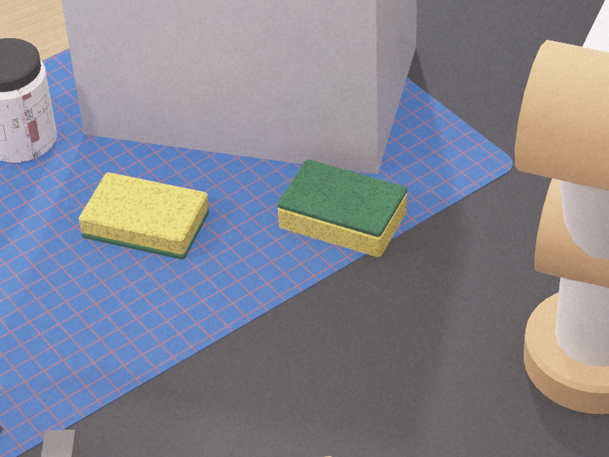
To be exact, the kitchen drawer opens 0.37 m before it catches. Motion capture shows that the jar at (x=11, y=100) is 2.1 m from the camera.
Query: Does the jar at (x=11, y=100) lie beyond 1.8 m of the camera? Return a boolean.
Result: True
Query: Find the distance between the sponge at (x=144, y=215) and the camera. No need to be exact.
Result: 2.1 m
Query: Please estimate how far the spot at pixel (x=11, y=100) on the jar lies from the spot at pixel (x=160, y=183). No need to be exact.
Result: 0.2 m
